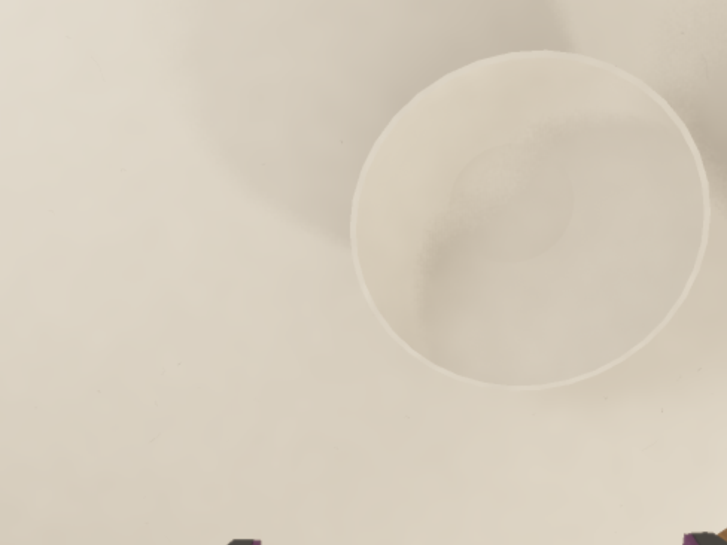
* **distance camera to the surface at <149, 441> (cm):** 46
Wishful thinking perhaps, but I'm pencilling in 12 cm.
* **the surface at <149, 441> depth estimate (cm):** 46
